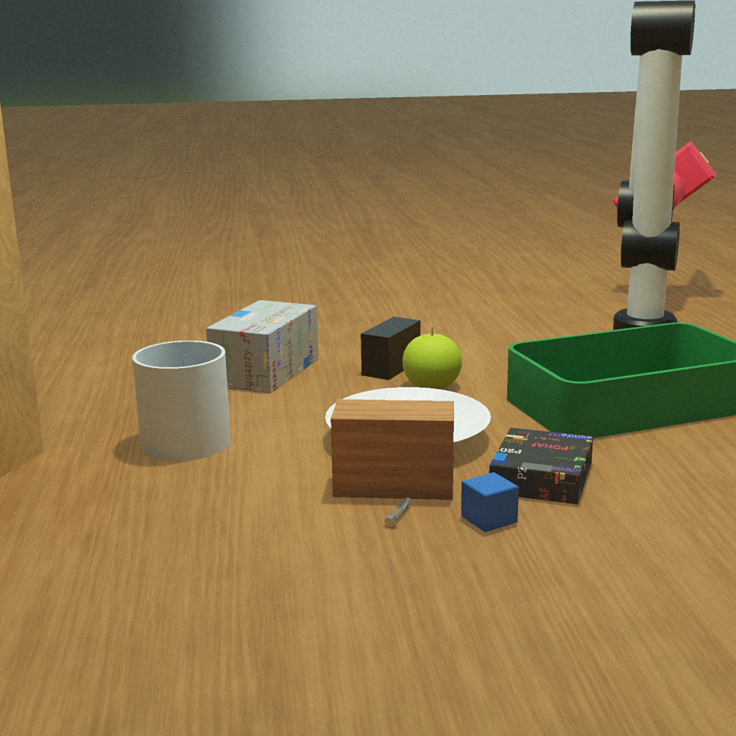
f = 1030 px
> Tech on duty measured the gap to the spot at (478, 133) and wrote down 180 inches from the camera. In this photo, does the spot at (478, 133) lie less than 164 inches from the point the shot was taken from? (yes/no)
No
